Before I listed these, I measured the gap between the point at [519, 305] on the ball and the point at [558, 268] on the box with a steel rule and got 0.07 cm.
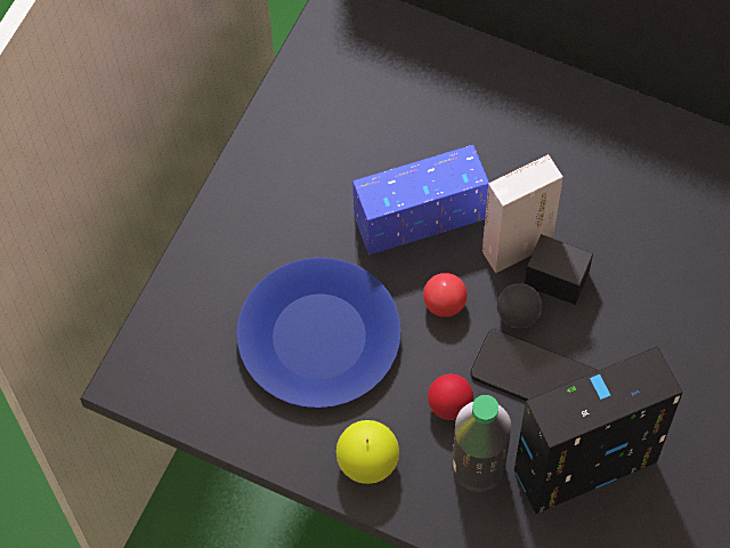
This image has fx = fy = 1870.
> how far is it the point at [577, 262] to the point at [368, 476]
0.38 meters
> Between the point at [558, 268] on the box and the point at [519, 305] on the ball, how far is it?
0.07 cm can't be right. It looks like about 0.07 meters.
